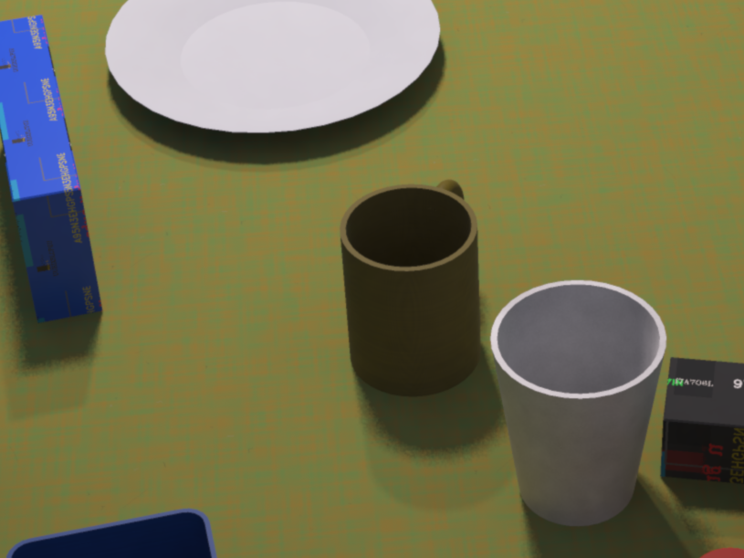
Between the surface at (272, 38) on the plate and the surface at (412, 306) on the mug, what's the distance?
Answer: 0.35 metres.
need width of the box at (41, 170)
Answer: 0.04 metres.
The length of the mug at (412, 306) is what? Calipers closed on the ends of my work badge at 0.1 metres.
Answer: 0.11 metres.
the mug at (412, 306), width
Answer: 0.07 metres.
